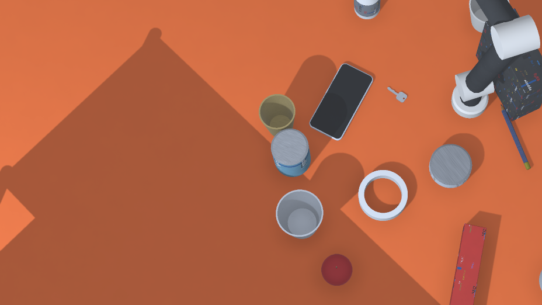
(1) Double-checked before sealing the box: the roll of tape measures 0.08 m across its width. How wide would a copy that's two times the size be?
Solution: 0.16 m.
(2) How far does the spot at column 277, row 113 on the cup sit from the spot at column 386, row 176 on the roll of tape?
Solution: Approx. 0.22 m.
